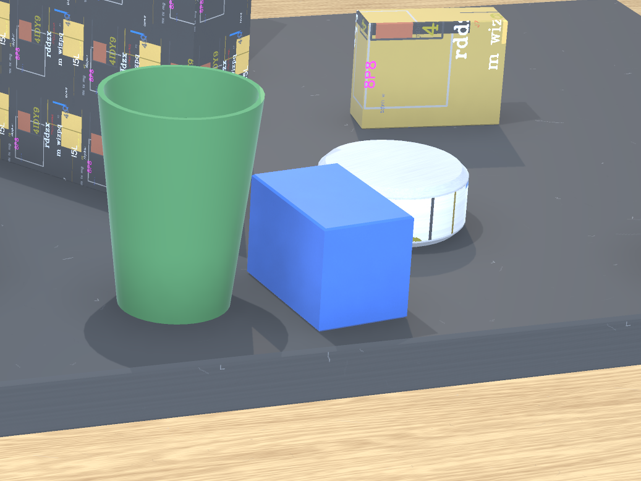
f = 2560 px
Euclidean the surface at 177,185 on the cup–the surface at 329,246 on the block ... 0.08 m
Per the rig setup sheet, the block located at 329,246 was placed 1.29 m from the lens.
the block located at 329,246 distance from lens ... 1.29 m
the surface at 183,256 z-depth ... 1.29 m
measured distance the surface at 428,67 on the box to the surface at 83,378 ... 0.42 m
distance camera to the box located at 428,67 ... 1.59 m
